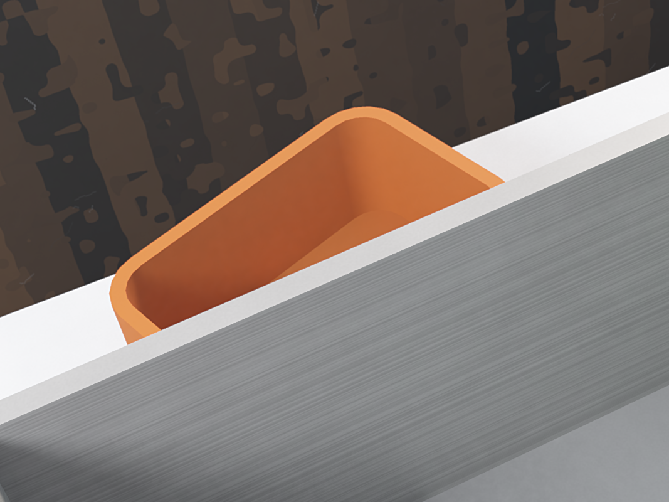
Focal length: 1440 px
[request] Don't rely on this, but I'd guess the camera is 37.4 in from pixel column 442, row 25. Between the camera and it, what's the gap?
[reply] 32.5 in
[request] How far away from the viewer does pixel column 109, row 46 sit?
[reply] 29.8 in
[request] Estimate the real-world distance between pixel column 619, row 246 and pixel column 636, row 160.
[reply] 1.3 in
